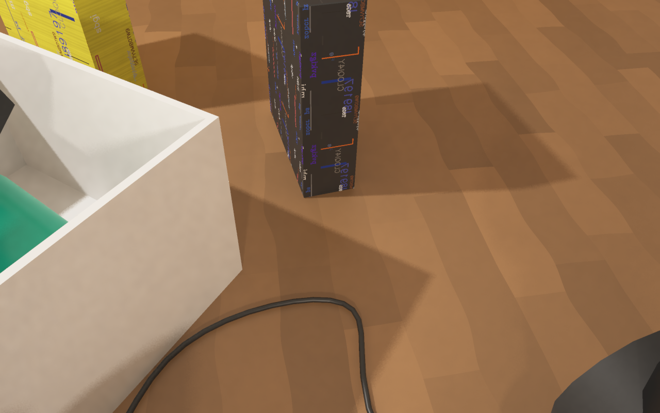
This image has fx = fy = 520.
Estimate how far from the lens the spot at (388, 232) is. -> Around 20.7 in.
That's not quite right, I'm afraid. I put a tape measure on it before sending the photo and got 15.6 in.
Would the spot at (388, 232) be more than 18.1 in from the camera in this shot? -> No.
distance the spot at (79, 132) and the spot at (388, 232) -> Around 9.1 in.
